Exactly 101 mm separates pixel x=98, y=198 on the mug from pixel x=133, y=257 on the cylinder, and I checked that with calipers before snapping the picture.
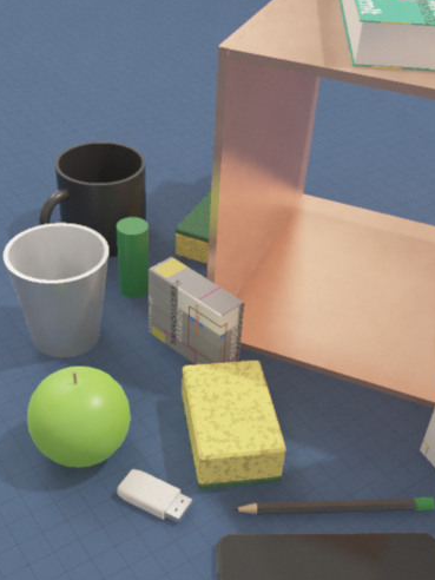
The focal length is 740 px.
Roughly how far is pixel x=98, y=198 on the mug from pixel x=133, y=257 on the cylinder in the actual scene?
101 mm
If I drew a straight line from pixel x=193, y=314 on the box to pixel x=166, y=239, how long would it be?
257 mm
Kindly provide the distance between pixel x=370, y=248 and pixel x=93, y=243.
393 mm
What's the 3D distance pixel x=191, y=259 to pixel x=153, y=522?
414 mm
